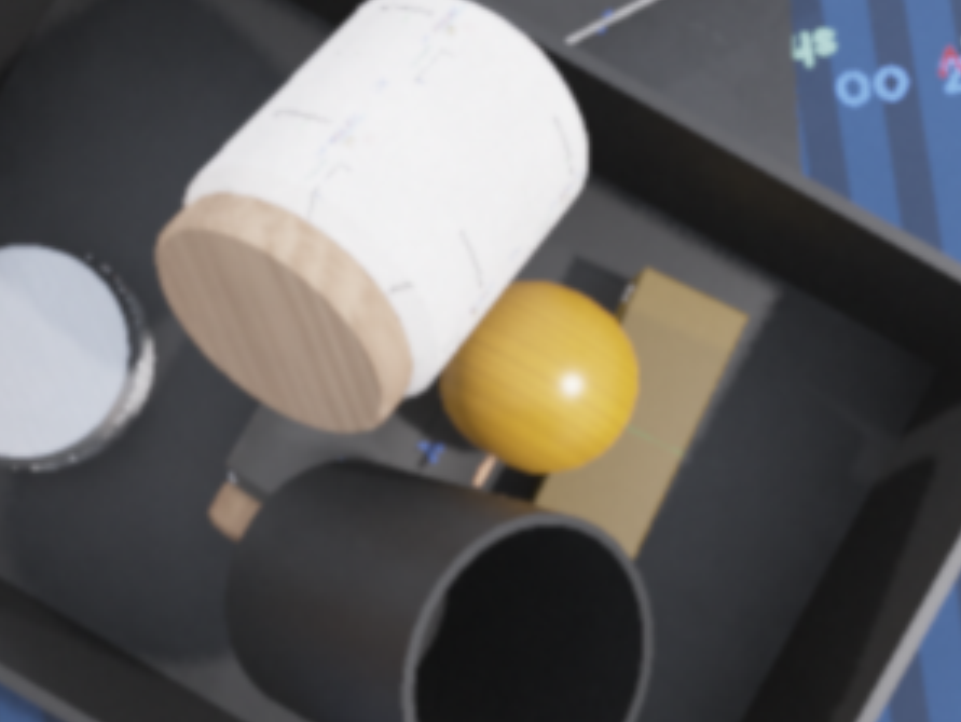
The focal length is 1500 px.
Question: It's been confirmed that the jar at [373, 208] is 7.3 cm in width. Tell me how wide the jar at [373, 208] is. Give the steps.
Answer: Actual size ≈ 7.3 cm (from the question)
No estimate is needed, so the answer is 7.3 cm.
